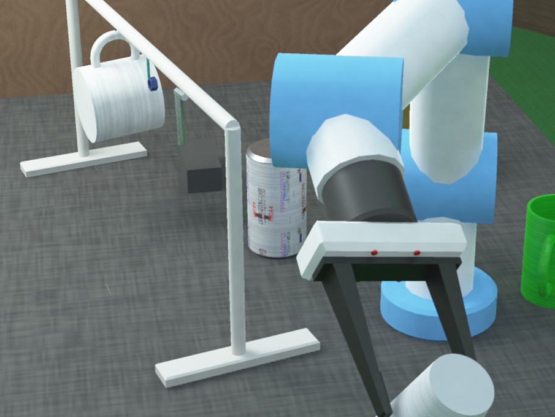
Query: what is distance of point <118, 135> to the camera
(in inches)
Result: Somewhere near 59 inches.
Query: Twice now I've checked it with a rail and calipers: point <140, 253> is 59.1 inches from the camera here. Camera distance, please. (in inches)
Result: 59.1 inches.
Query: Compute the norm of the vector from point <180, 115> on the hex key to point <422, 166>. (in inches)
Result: 9.7 inches
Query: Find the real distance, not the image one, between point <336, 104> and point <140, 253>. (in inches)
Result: Straight line: 21.8 inches.
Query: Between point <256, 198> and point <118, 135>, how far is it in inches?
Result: I get 6.9 inches.
